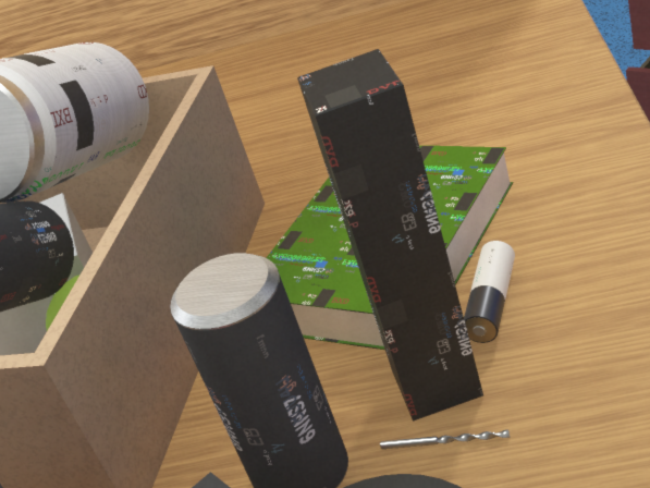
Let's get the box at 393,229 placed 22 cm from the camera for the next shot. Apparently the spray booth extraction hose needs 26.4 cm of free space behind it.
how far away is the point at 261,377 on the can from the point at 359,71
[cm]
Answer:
14.8
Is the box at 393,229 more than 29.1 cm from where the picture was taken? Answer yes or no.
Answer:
Yes
